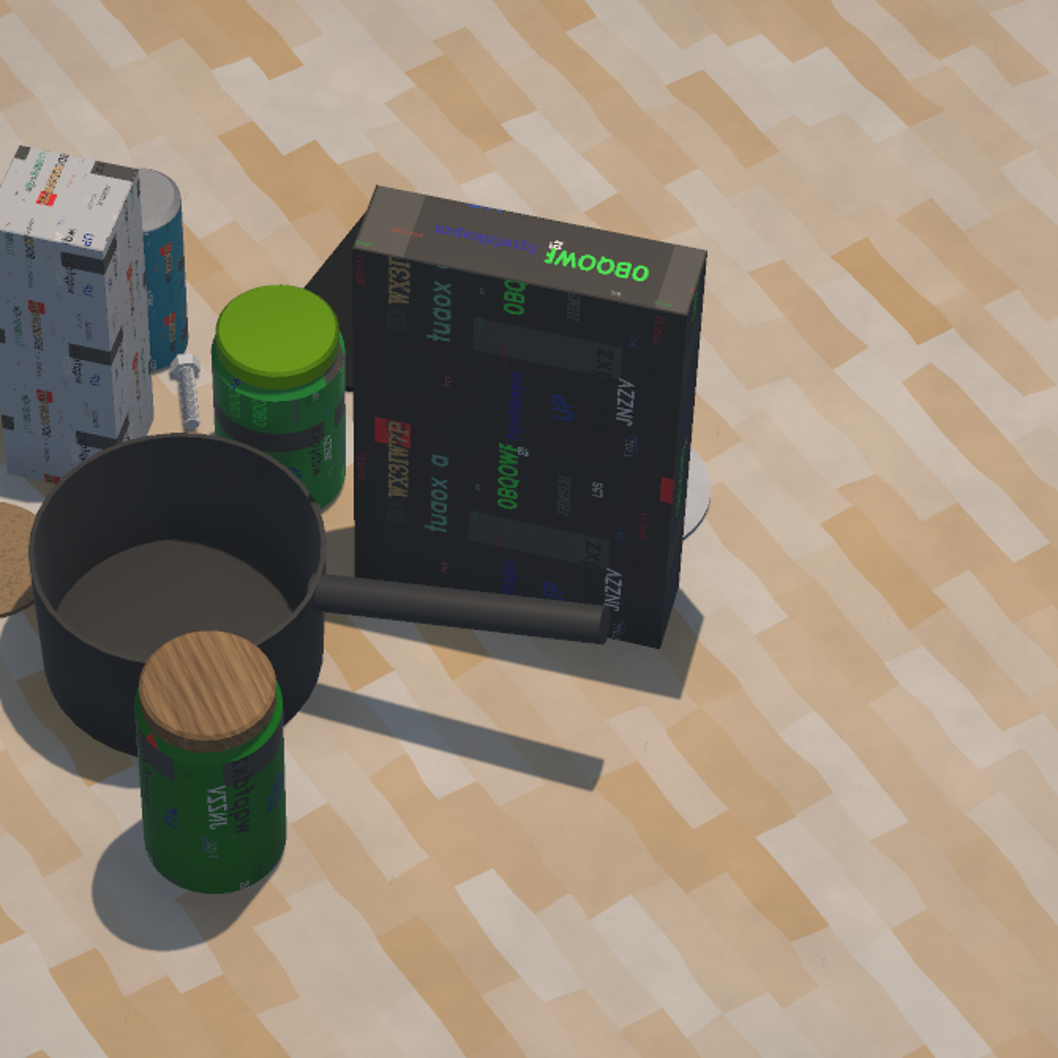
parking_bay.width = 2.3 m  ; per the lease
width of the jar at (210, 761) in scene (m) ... 0.08
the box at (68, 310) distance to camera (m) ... 2.46
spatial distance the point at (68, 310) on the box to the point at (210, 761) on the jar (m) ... 0.31
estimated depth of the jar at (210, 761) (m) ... 2.29
